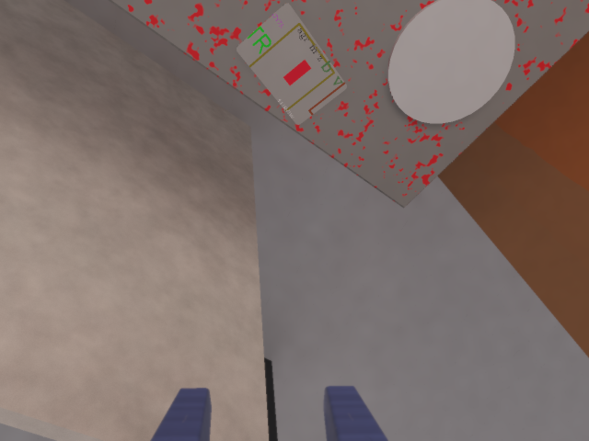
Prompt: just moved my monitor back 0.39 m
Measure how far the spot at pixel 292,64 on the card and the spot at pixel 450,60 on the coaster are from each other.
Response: Around 0.131 m.

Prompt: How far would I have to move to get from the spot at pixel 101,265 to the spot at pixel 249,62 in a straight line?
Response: Around 0.282 m.

